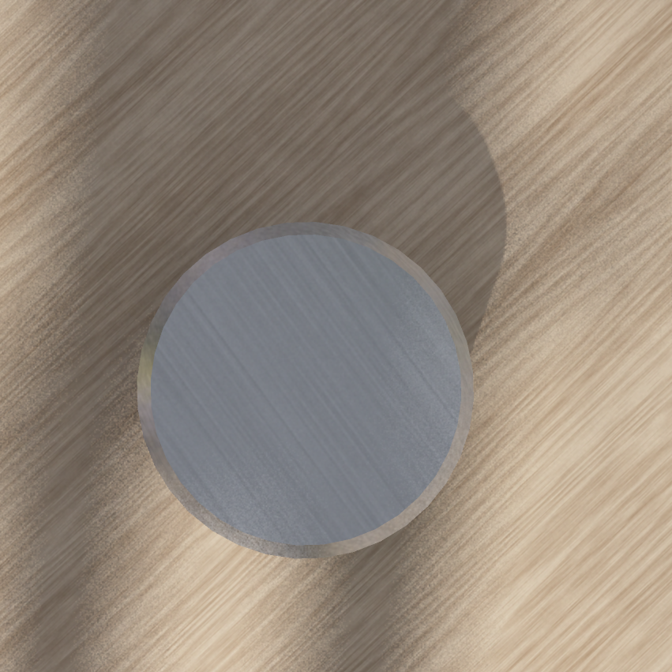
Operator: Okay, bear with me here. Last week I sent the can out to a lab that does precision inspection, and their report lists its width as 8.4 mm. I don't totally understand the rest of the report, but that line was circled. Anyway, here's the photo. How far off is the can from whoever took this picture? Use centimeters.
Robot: around 21.4 centimeters
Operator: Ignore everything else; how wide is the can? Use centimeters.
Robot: I think there's been a mix-up: it looks like 8.4 centimeters, not 8.4 mm.
